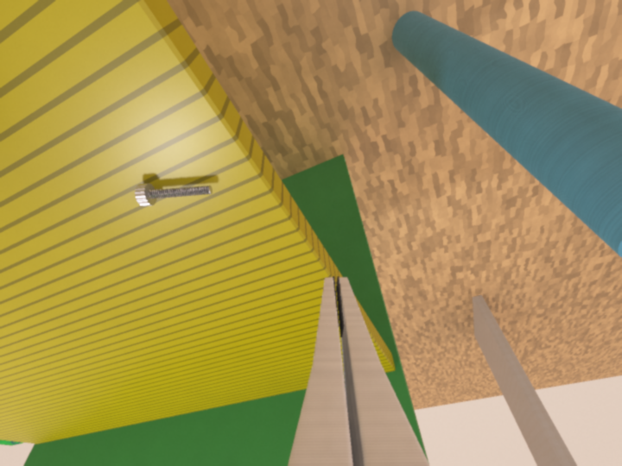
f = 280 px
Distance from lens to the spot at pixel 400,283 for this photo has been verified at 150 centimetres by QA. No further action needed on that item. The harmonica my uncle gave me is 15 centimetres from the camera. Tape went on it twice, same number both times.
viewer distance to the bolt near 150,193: 17.5 centimetres
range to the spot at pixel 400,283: 150 centimetres
